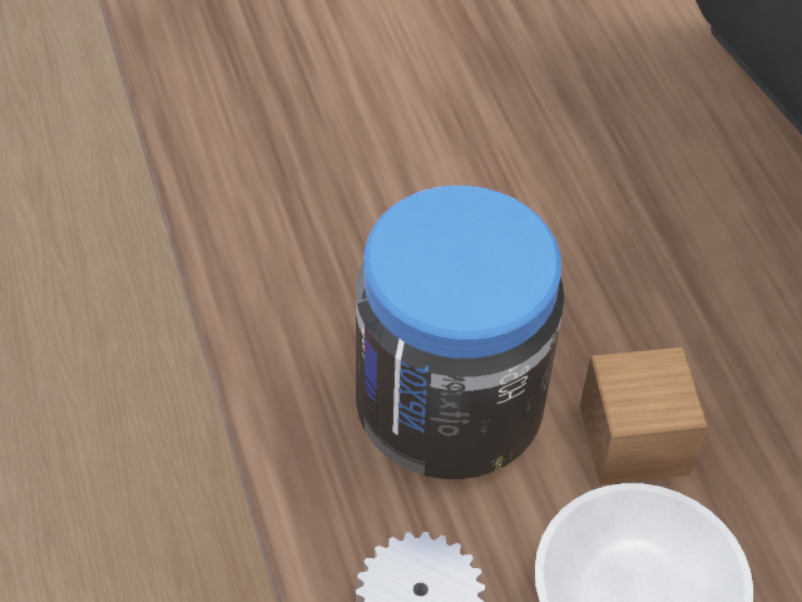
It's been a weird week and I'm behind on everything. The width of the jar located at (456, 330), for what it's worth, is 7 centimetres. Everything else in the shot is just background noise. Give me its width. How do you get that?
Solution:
True size = 7.0 cm (from the question)
So the width is 7.0 cm.
